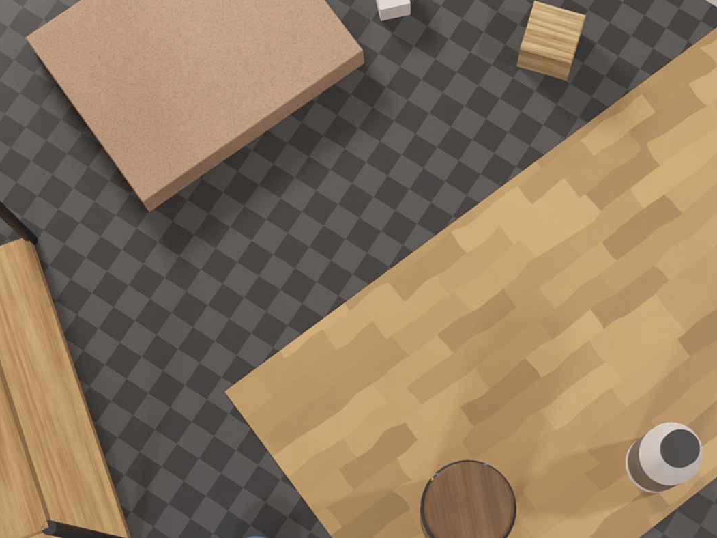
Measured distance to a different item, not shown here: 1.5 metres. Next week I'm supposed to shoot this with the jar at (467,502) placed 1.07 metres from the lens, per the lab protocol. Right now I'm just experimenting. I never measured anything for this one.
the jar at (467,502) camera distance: 1.25 metres.
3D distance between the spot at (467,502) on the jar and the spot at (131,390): 0.35 metres.
